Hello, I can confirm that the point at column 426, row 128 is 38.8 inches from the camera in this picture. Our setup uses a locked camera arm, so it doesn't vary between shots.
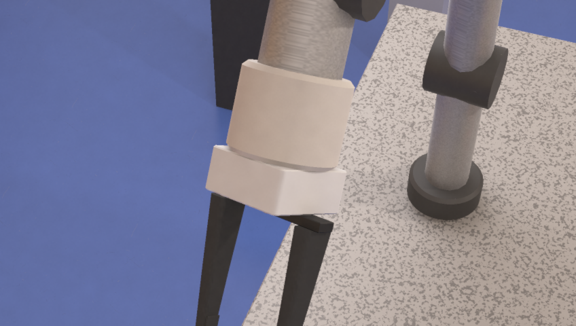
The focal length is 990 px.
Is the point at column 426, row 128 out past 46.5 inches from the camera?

no

